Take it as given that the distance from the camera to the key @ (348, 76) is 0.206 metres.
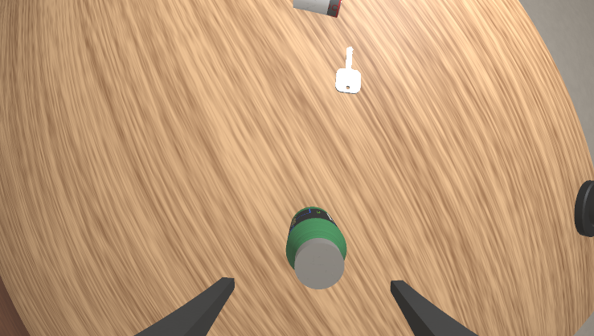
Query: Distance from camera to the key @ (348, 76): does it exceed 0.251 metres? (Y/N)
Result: N
